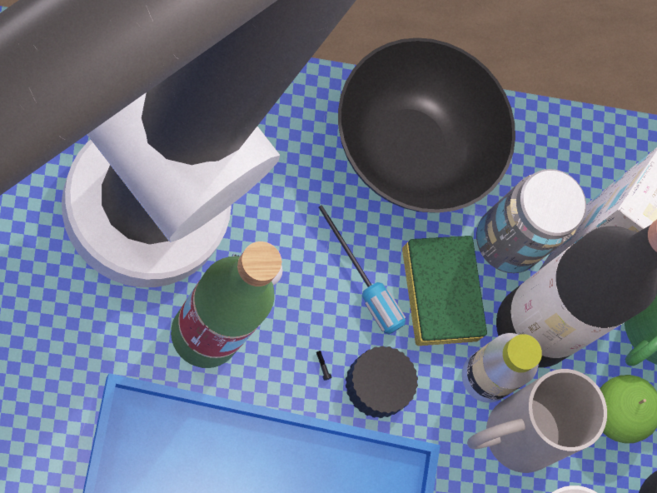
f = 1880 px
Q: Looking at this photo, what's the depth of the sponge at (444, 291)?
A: 164 cm
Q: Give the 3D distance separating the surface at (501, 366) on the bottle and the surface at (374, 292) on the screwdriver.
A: 13 cm
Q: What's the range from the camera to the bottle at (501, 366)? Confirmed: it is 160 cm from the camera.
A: 160 cm
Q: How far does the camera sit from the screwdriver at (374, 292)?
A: 165 cm
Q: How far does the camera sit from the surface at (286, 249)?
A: 167 cm
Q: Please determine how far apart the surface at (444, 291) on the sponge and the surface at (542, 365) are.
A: 11 cm
